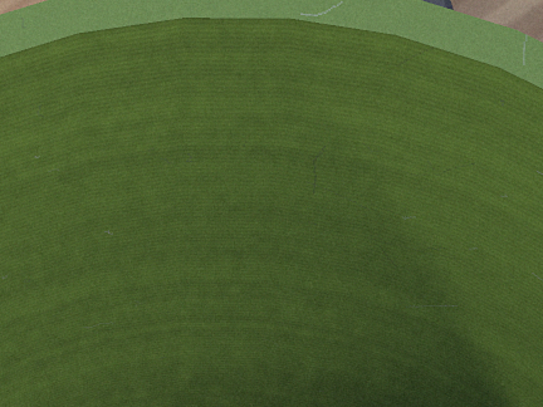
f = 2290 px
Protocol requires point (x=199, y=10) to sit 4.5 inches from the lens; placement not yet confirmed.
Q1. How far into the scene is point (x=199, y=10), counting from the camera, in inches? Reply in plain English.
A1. I'd say 5.7 inches.

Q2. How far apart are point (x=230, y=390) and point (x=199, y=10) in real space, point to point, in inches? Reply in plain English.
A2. Just about 2.5 inches.

